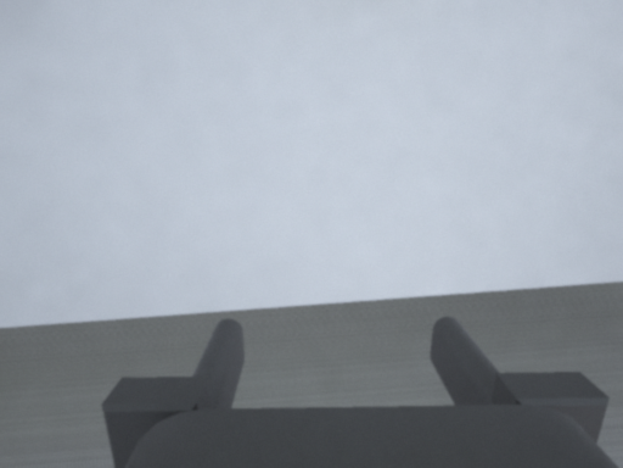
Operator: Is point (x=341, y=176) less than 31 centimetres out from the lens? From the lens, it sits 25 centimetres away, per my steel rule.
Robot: Yes
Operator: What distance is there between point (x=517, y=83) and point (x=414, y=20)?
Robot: 8 centimetres
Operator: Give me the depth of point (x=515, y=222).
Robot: 26 centimetres
